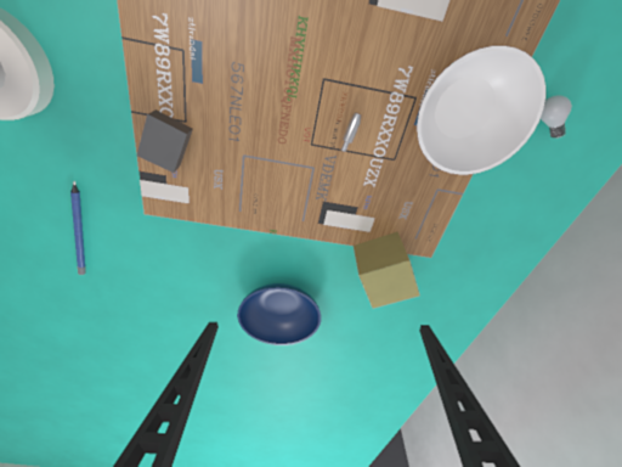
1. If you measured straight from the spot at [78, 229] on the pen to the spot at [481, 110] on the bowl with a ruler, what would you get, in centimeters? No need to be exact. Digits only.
45
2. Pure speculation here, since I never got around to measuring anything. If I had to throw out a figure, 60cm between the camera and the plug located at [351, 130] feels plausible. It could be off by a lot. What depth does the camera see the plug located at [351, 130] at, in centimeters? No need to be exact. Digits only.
29
